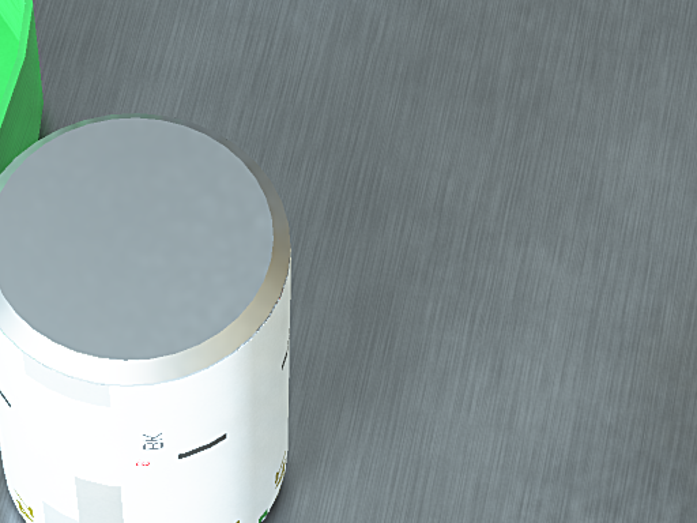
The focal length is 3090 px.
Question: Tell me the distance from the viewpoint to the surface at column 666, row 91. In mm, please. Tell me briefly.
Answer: The surface at column 666, row 91 sits 873 mm from the camera.

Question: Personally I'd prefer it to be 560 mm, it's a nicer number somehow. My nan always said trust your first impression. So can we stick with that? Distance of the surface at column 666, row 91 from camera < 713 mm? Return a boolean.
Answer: False

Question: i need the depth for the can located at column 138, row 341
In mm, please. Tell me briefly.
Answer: The can located at column 138, row 341 is at a depth of 701 mm.

